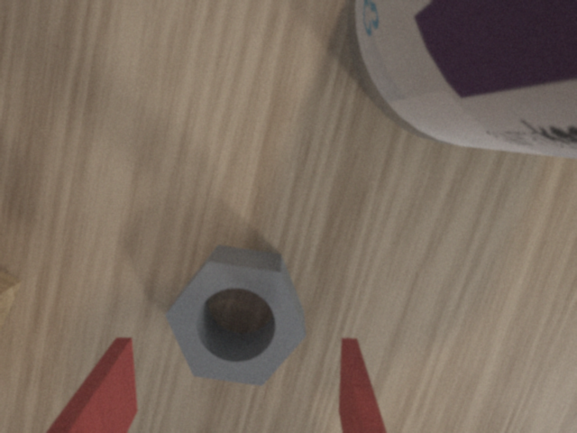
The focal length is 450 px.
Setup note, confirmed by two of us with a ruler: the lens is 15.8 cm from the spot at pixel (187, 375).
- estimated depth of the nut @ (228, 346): 14.4 cm
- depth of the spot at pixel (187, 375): 15.8 cm
